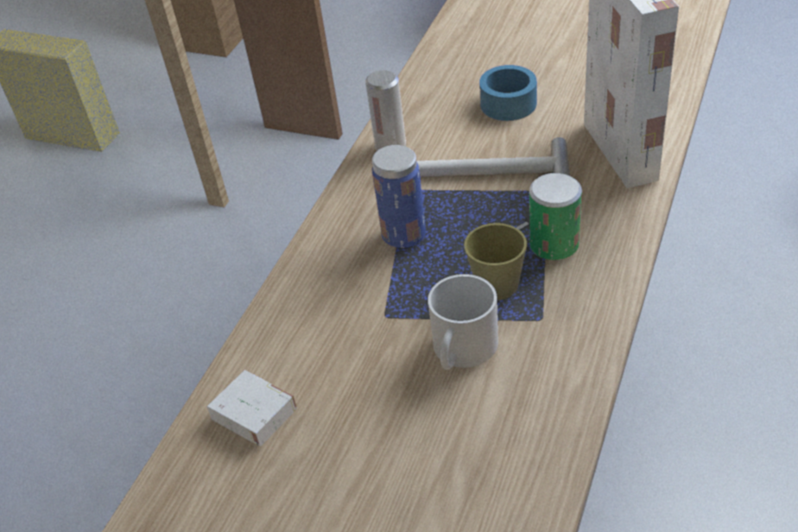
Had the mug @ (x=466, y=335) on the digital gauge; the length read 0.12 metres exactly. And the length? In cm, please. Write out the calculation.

Physical size = 12.0 cm (your figure)
There's nothing to calculate: the length is 12.0 cm.
